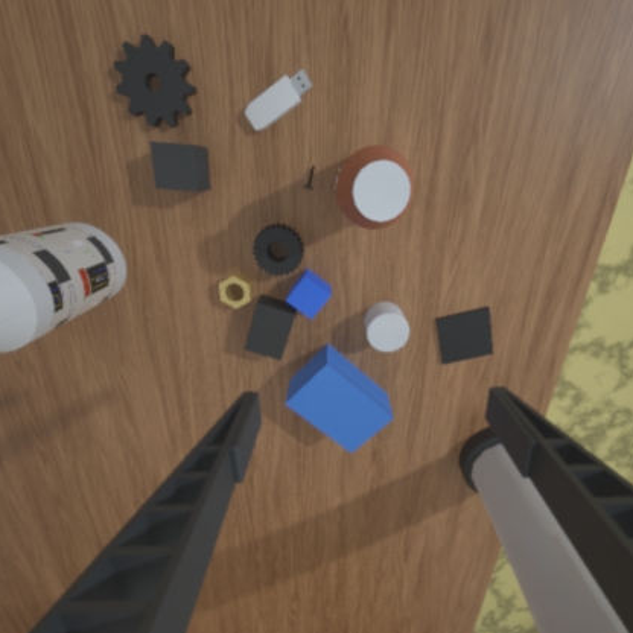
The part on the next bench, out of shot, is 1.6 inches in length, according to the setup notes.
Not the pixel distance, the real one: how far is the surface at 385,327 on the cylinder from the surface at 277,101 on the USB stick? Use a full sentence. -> Measured in 3D, the distance from the surface at 385,327 on the cylinder to the surface at 277,101 on the USB stick is 7.4 inches.
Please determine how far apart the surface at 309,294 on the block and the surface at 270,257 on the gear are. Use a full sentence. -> A string stretched from the surface at 309,294 on the block to the surface at 270,257 on the gear would measure 1.7 inches.
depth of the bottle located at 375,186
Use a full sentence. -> The distance between the lens and the bottle located at 375,186 is 7.8 inches.
